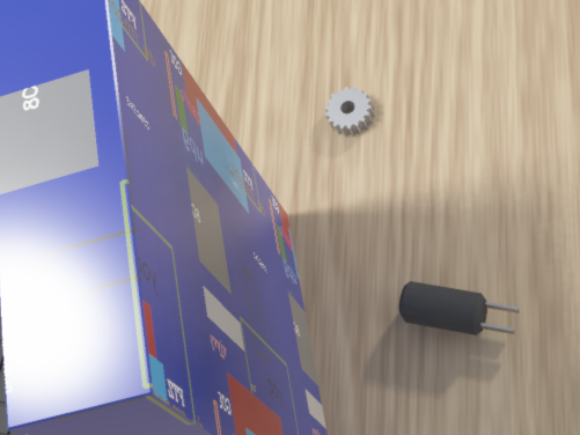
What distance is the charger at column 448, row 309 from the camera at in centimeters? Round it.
approximately 66 centimeters
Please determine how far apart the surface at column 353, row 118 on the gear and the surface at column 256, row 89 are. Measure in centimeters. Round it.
approximately 8 centimeters
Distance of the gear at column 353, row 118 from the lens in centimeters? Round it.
approximately 74 centimeters
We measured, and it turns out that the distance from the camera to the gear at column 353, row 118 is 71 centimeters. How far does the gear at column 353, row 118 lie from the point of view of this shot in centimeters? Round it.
71 centimeters
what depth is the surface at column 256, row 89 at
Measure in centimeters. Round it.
approximately 75 centimeters
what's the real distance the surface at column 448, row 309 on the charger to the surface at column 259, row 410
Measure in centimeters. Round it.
approximately 16 centimeters
